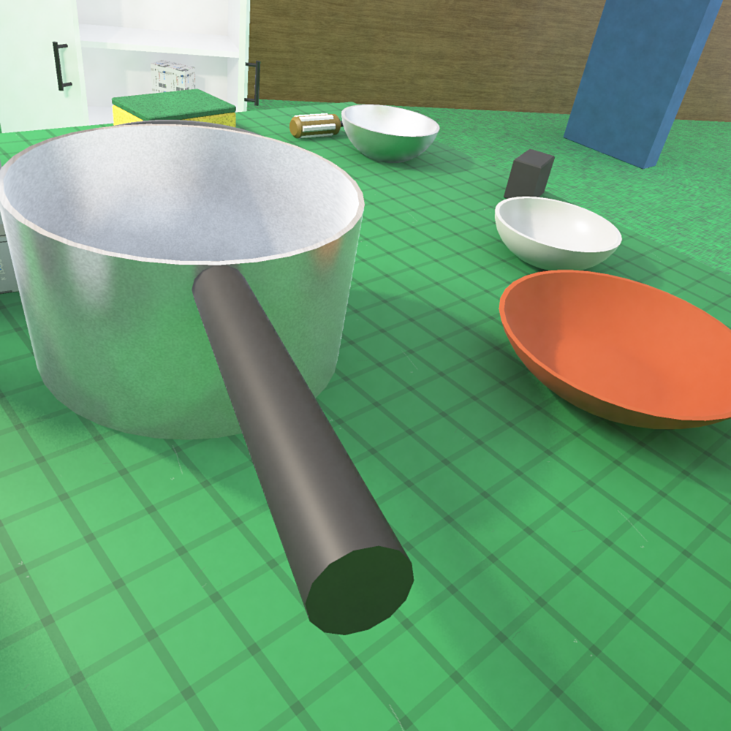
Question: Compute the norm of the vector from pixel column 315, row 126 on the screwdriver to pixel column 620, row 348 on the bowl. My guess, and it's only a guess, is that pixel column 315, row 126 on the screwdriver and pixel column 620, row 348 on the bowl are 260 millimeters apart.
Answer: 410 millimeters

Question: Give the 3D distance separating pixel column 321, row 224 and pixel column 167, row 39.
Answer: 1701 millimeters

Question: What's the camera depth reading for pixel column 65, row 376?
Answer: 303 millimeters

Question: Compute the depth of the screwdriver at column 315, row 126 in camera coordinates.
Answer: 678 millimeters

